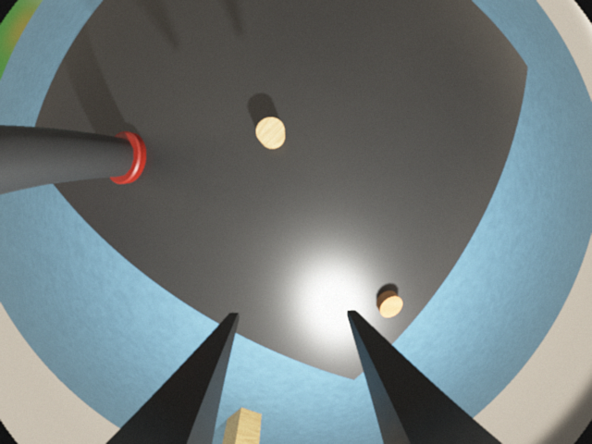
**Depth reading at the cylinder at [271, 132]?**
I'd say 26.5 cm.

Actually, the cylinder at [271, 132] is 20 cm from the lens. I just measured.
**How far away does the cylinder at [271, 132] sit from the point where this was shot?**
From what you told me, 20 cm.

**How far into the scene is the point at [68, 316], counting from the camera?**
The depth is 81.7 cm.

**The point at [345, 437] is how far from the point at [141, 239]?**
Straight line: 190.8 cm.

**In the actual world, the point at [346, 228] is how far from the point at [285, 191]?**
It comes to 8.2 cm.

